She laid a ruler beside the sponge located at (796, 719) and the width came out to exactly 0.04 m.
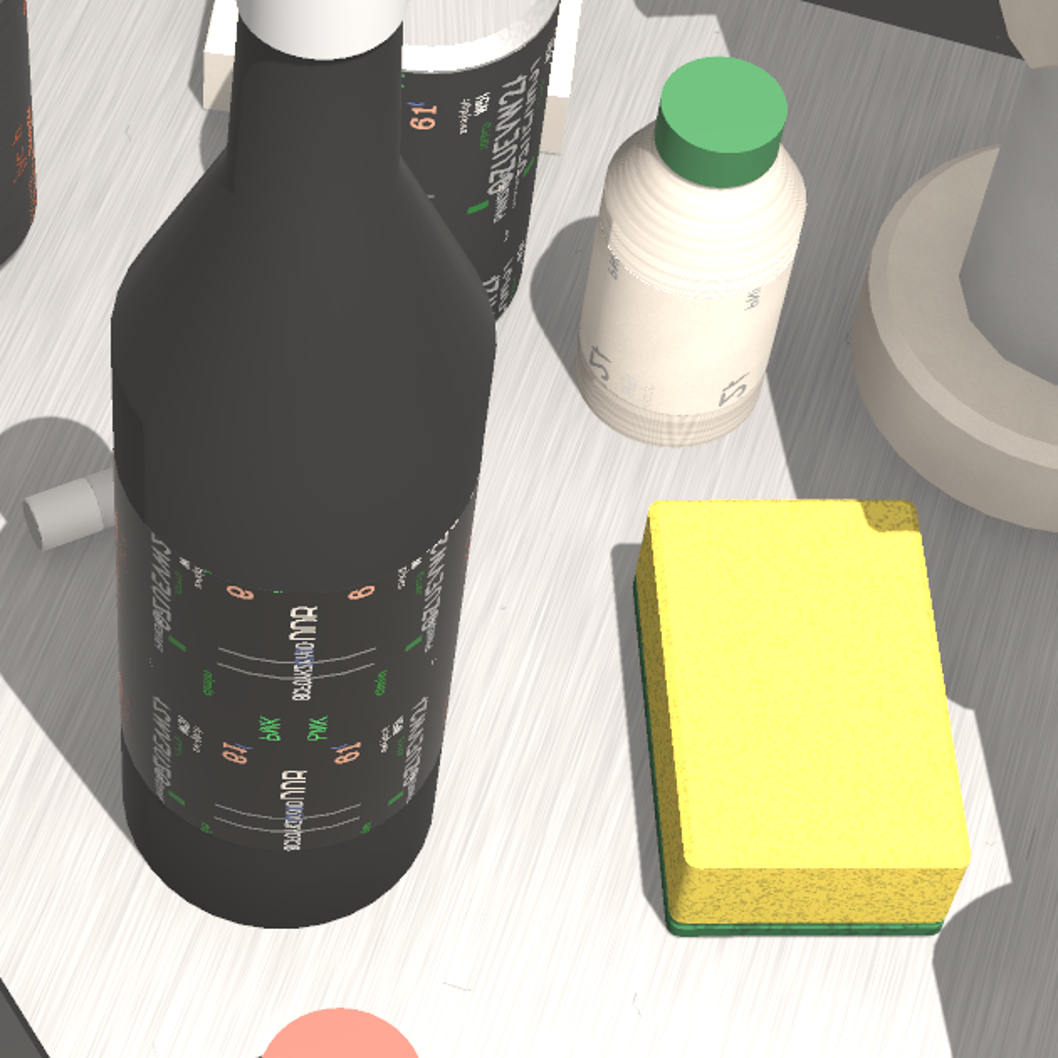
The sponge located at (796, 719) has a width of 0.04 m.
